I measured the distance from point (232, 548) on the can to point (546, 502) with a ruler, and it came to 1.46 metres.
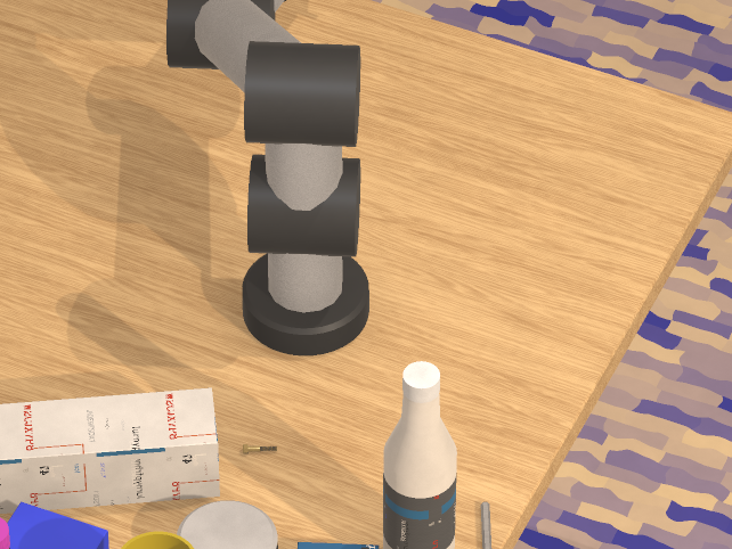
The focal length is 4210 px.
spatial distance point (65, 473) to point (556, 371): 0.59 metres
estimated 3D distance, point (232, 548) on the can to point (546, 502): 1.46 metres
